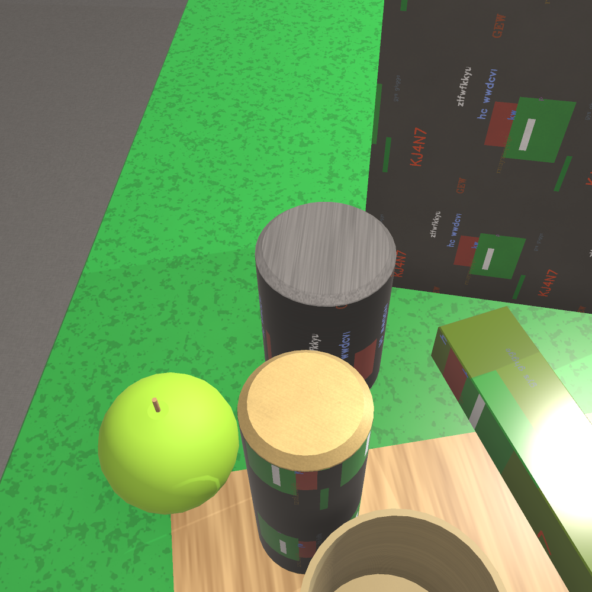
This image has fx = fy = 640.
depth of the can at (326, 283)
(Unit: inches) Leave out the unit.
12.5
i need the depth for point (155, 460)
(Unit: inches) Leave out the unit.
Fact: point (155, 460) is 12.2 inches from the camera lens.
12.2
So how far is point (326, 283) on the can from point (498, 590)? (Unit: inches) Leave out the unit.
6
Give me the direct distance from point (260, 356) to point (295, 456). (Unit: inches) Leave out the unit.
7.6
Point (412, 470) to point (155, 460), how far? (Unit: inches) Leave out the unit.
5.8
